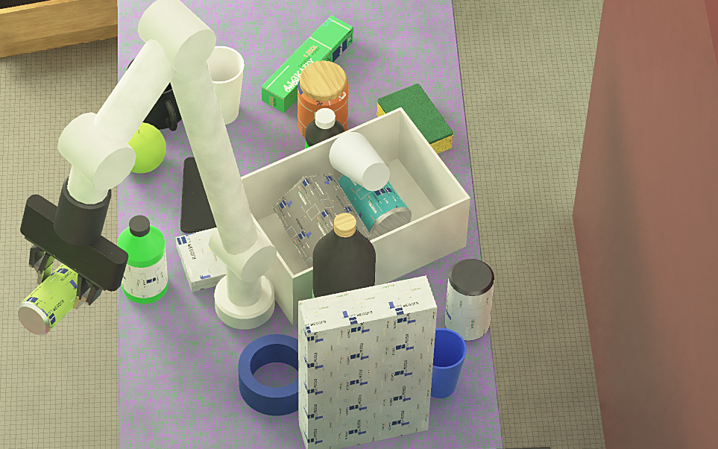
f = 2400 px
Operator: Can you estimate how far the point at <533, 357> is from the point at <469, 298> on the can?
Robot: About 1.03 m
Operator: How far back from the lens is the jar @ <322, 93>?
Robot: About 3.66 m
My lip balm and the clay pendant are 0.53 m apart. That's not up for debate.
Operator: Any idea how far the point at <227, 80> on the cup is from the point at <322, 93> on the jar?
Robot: About 0.19 m
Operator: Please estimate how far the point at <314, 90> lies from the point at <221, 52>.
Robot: About 0.17 m
